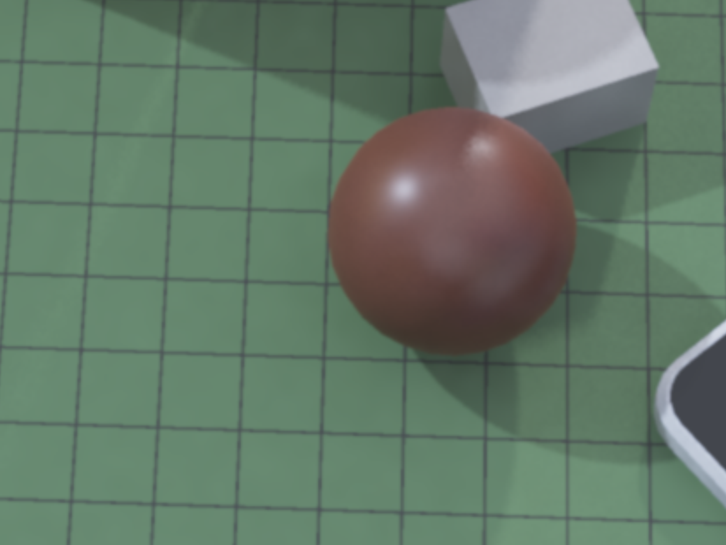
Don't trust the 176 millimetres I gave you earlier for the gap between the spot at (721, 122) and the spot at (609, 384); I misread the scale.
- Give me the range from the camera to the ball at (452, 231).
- 554 millimetres.
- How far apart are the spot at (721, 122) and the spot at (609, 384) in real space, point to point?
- 57 millimetres.
